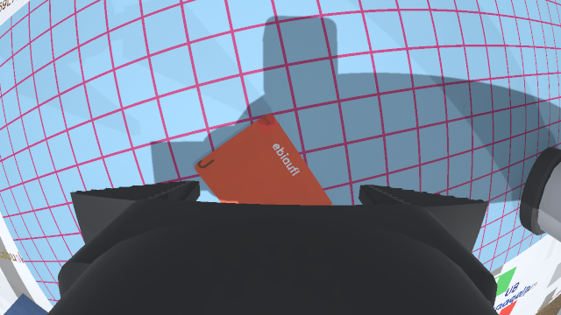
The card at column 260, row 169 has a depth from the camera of 0.147 m.
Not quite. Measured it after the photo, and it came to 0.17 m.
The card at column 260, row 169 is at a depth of 0.17 m.
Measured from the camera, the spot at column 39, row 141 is 0.153 m away.
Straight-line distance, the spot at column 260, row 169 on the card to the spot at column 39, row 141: 0.192 m.
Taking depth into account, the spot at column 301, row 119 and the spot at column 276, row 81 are 0.028 m apart.
